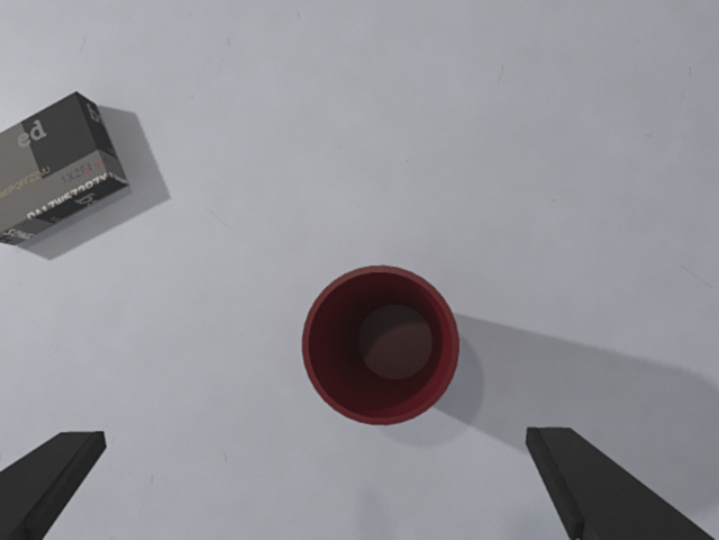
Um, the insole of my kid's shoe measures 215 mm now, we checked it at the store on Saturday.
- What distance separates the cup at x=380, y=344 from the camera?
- 313 mm
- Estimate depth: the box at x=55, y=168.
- 337 mm
